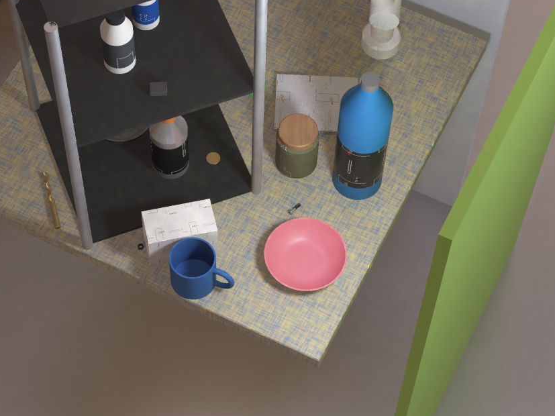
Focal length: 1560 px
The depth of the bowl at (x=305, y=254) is 2.69 meters.
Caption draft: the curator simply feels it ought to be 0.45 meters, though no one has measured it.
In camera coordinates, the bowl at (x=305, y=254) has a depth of 2.69 meters.
